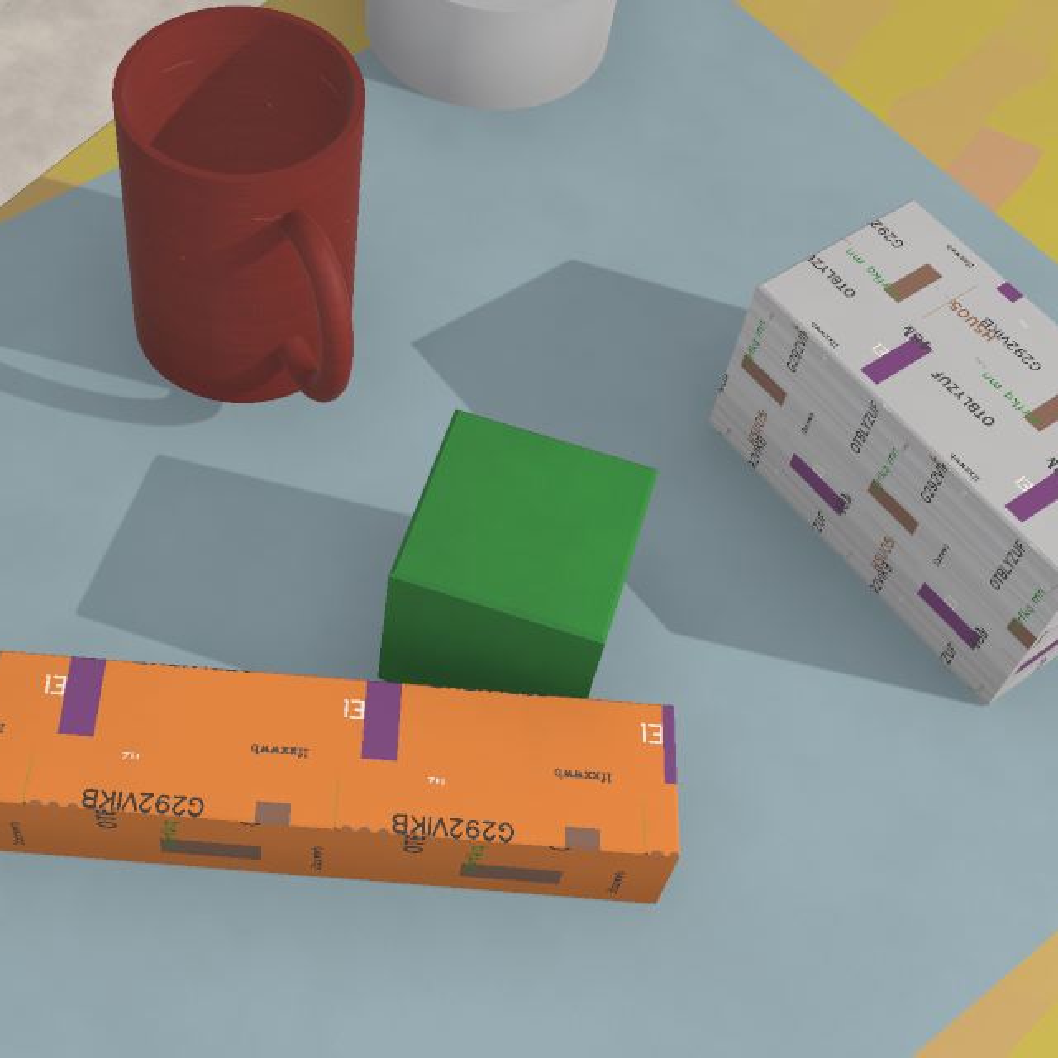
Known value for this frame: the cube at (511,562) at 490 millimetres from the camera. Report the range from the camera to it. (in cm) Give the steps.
Distance from the camera = 49.0 cm (as stated)
No estimate is needed, so the answer is 49.0 cm.
